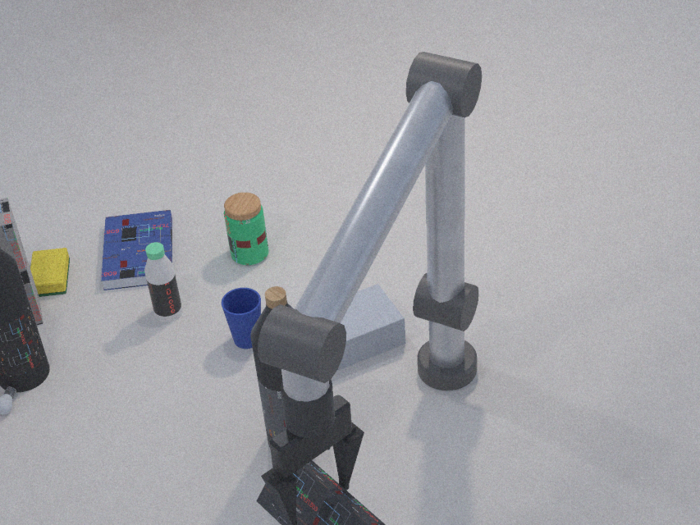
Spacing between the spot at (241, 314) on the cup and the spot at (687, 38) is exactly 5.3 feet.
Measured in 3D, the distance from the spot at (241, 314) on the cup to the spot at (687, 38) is 5.3 feet.
